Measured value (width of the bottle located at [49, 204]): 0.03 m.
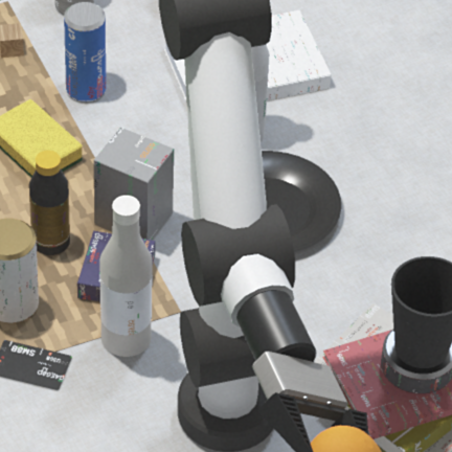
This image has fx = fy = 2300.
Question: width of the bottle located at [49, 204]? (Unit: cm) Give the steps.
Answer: Actual size ~ 3.0 cm (given)
No estimate is needed, so the answer is 3.0 cm.
